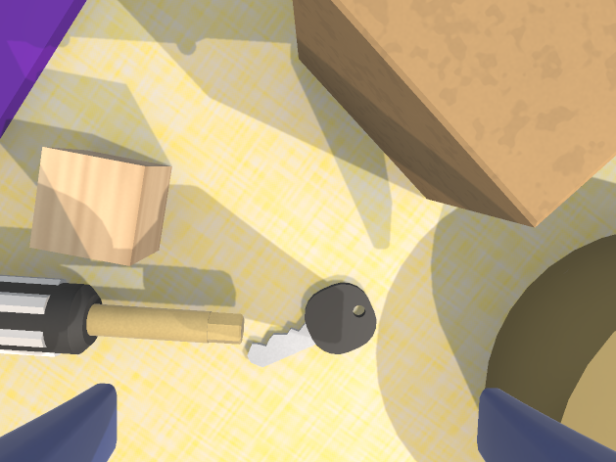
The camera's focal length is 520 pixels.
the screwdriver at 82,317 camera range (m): 0.152
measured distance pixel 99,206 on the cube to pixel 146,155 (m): 0.031
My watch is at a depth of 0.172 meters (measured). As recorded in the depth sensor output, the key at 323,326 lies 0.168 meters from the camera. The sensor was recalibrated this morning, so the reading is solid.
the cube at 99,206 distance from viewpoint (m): 0.139
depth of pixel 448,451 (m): 0.176
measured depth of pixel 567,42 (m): 0.081
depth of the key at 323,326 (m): 0.168
